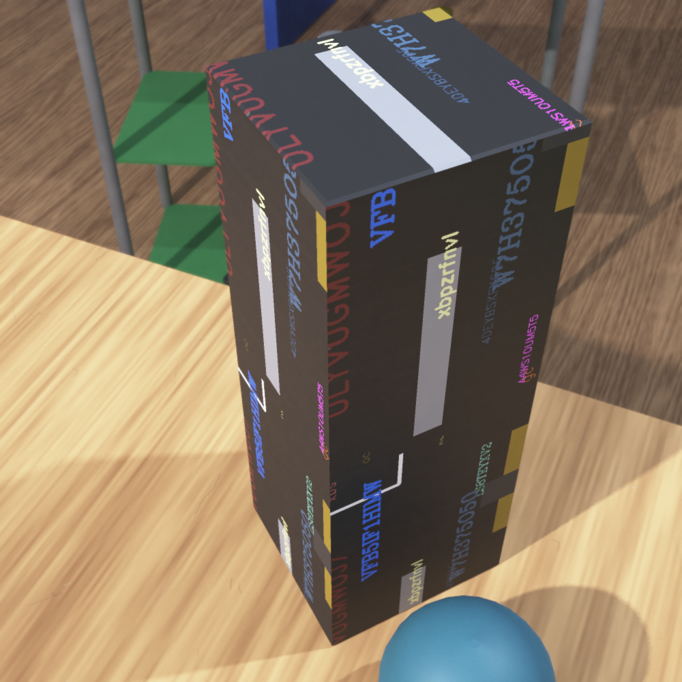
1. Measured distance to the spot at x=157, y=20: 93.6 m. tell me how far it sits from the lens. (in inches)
It looks closer to 93.6 inches, so I'd double-check that 93.6 m.
